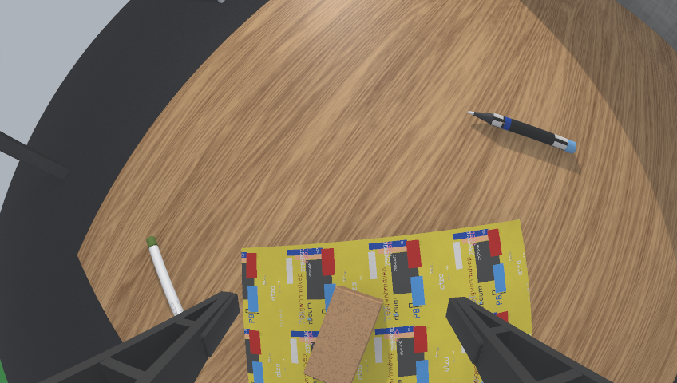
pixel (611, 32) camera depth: 22 cm
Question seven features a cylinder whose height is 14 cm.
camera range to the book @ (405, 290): 18 cm
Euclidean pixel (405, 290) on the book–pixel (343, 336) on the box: 5 cm
